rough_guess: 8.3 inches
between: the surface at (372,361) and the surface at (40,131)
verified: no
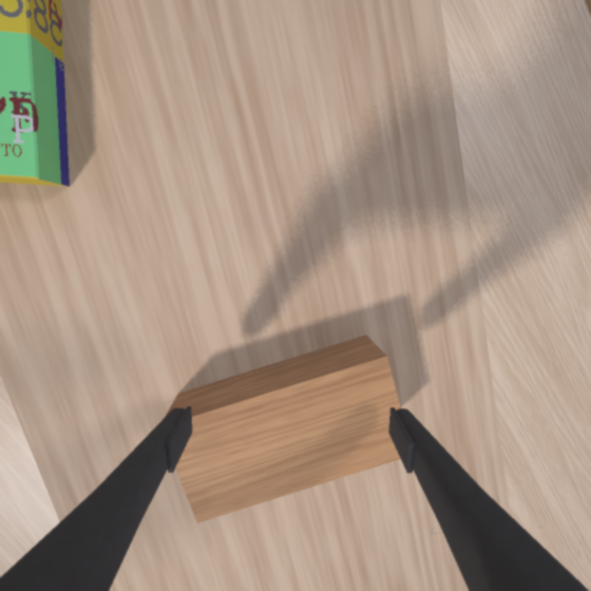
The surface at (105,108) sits 6.9 inches from the camera.
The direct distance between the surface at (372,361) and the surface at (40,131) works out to 7.1 inches.
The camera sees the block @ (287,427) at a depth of 6.7 inches.
